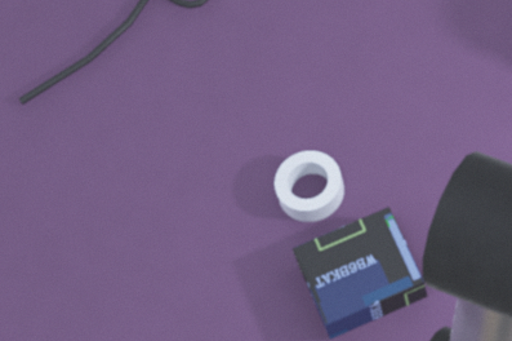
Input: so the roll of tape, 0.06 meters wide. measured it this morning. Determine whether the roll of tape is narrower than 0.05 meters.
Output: no
